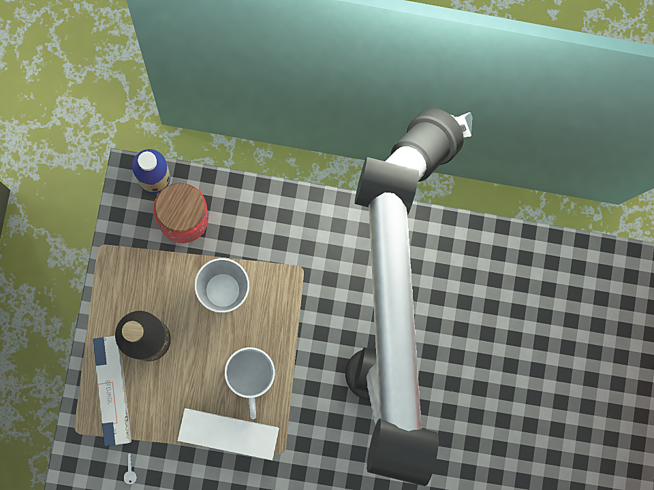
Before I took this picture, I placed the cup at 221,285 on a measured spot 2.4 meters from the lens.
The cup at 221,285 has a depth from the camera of 2.4 meters.
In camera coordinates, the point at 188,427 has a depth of 2.3 meters.
